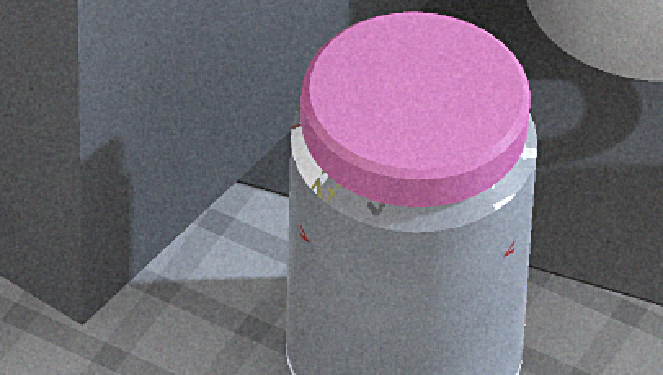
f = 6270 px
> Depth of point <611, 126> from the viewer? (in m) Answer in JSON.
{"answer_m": 1.83}
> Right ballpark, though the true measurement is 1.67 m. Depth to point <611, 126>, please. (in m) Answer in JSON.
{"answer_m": 1.67}
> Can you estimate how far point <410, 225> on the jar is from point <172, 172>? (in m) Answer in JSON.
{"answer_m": 0.11}
